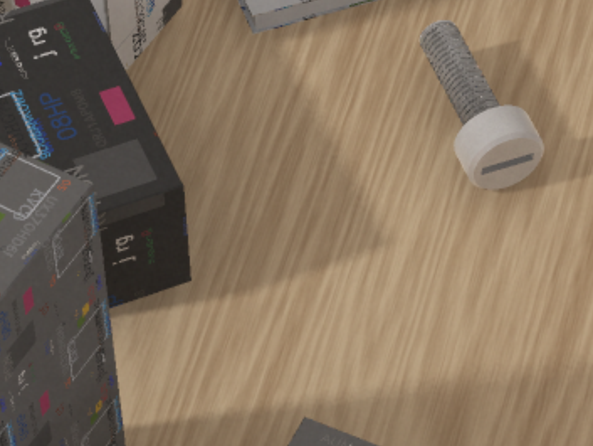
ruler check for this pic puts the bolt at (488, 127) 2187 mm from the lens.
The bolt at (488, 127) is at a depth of 2187 mm.
